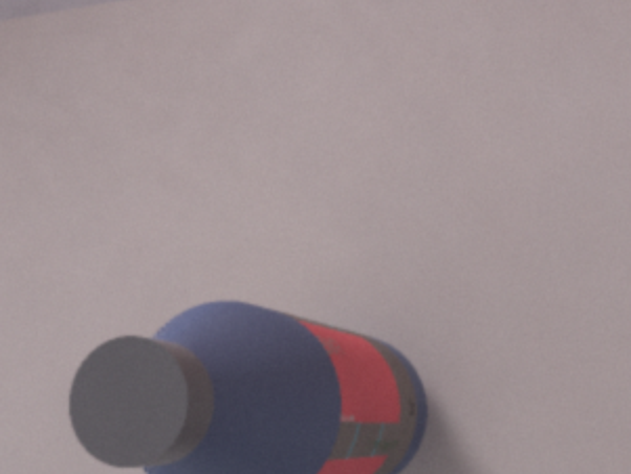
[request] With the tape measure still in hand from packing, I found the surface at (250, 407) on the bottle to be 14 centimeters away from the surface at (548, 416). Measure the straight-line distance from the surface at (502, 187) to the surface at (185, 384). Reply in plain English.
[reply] I get 17.9 centimeters.
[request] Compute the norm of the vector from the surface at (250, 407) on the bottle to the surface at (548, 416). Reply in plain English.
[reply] You said it's 14 centimeters.
